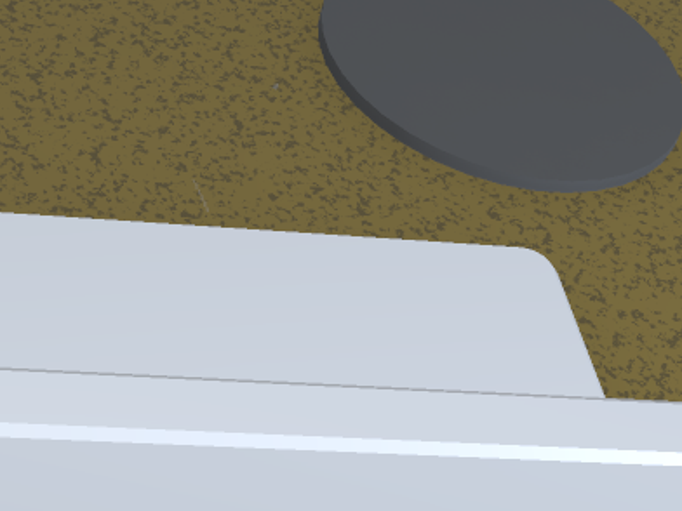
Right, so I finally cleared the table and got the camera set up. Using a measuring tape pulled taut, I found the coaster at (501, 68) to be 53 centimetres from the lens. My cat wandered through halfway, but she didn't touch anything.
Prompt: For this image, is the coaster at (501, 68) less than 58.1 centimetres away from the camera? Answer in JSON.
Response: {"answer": true}

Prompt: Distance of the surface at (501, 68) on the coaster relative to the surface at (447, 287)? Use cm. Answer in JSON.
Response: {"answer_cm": 9.1}

